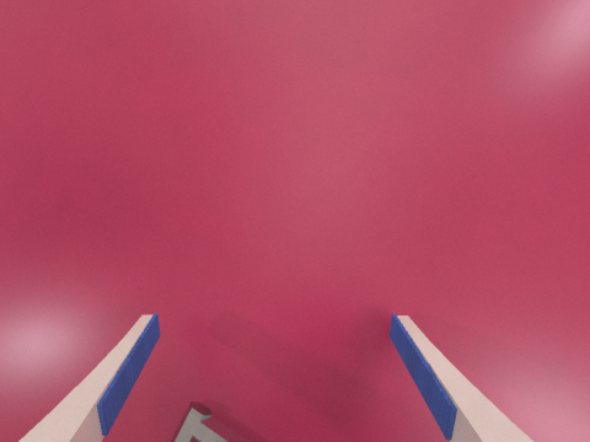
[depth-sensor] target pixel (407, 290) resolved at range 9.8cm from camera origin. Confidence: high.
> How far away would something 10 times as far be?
98cm
